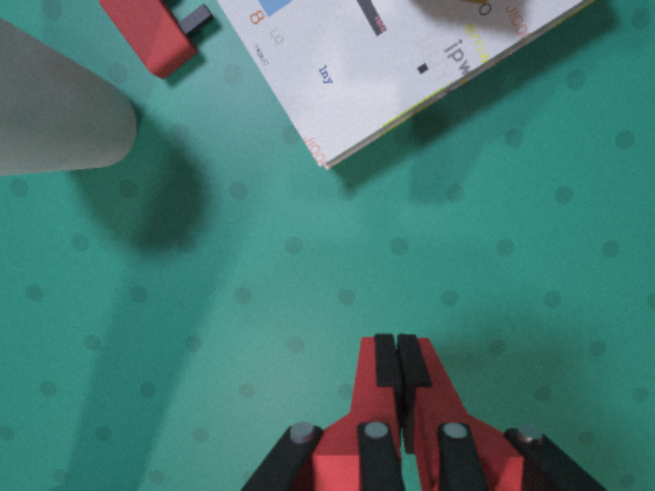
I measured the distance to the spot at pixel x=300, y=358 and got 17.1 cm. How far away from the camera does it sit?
17.1 cm.

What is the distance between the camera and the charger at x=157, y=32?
14.3 cm.

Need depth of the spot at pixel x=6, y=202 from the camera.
17.2 cm.

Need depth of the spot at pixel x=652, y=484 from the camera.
16.4 cm.

